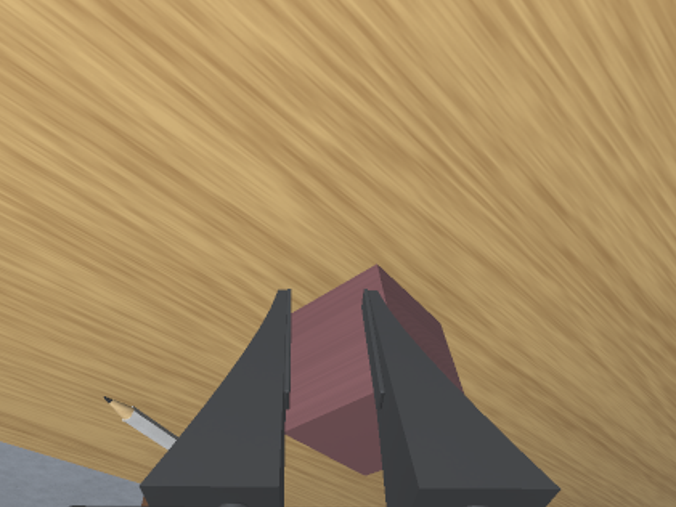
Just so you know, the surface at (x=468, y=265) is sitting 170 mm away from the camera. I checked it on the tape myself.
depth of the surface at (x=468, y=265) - 170 mm
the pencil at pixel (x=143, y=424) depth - 220 mm
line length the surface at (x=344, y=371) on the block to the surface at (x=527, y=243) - 79 mm
